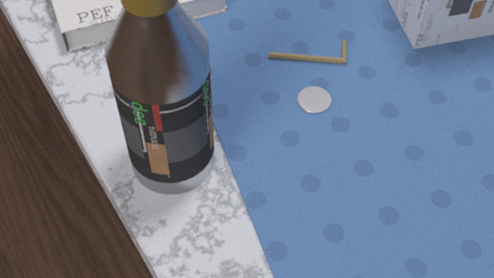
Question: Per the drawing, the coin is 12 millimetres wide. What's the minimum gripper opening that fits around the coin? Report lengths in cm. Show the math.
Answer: Real size: about 1.2 cm, as given
No estimate is needed, so the answer is 1.2 cm.
